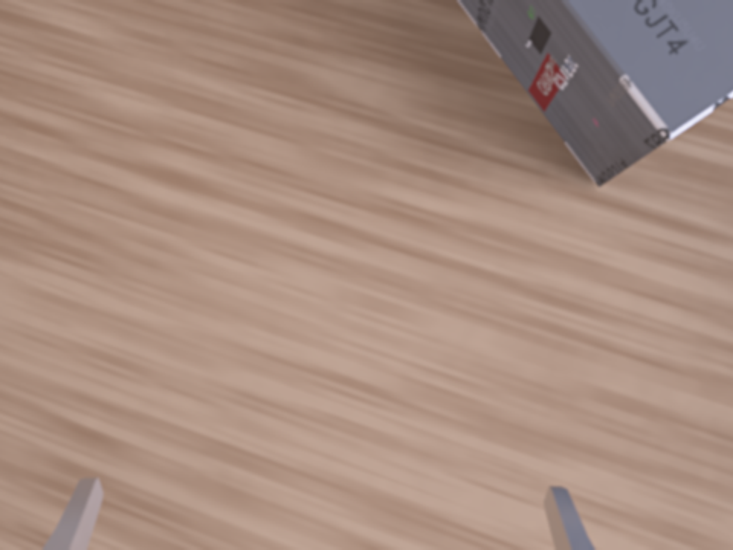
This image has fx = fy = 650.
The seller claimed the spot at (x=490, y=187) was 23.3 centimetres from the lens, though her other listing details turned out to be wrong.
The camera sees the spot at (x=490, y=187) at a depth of 21.1 centimetres.
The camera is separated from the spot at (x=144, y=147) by 22 centimetres.
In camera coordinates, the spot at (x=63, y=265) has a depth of 22 centimetres.
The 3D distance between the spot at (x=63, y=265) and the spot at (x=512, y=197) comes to 15.3 centimetres.
